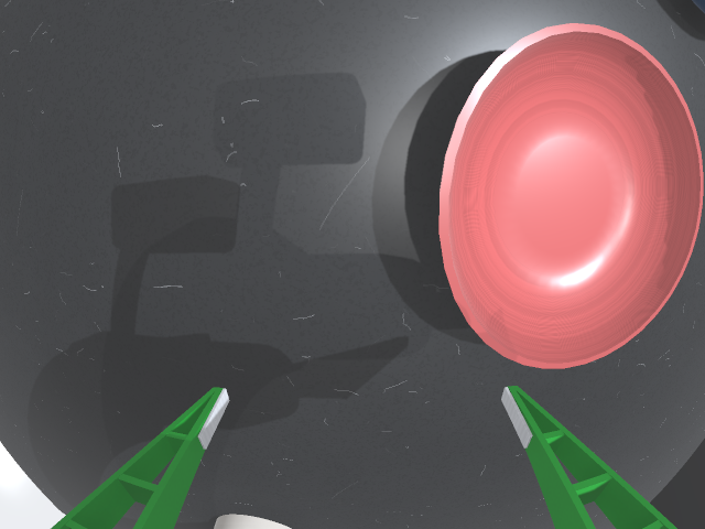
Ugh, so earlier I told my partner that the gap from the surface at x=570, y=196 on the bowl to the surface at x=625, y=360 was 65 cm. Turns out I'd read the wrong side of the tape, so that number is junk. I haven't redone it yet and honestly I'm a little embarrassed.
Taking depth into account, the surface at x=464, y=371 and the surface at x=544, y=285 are 6 cm apart.
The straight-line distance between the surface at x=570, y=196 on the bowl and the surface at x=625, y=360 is 13.1 cm.
